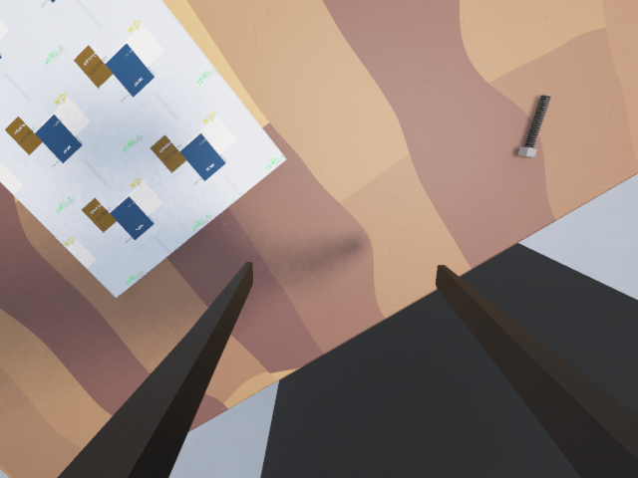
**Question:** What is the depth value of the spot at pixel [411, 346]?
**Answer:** 65.1cm

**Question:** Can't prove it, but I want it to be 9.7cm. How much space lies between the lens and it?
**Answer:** 65.1cm

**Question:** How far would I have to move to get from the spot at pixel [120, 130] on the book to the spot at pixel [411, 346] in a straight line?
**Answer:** 59.4cm

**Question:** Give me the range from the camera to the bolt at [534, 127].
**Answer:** 21.2cm

